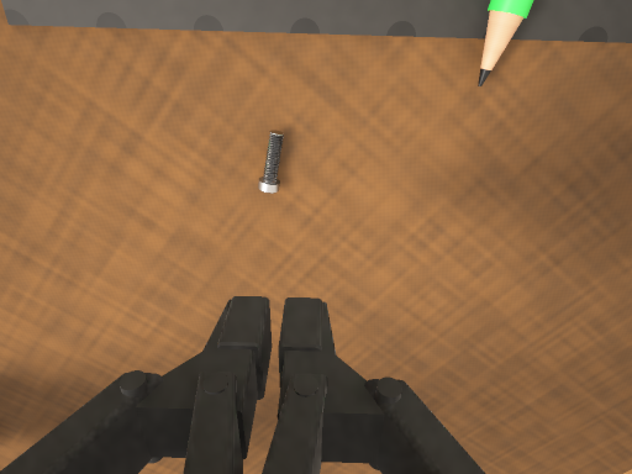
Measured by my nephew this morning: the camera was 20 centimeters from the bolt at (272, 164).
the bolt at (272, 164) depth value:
20 centimeters
